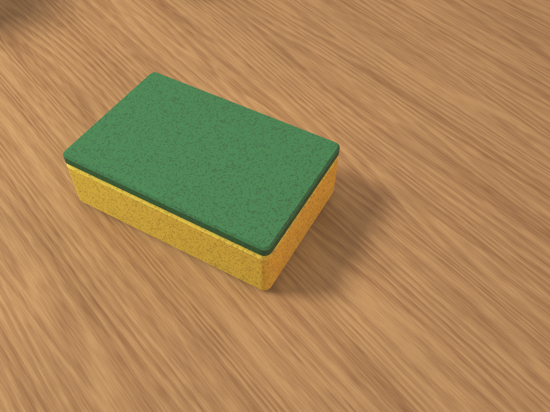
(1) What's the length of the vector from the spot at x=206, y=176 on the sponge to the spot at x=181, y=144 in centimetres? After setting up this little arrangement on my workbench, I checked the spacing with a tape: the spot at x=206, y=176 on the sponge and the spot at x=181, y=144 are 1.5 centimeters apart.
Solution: 1.5 centimeters
